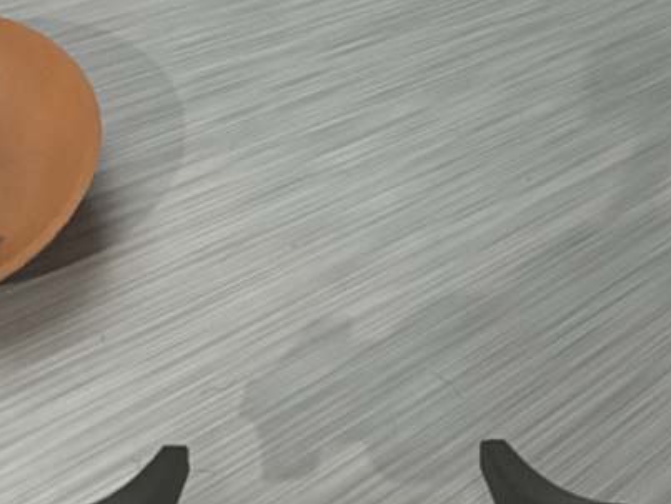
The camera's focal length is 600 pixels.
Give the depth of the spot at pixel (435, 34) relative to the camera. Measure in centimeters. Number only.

28

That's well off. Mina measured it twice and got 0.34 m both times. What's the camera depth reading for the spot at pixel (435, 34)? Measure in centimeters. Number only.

34

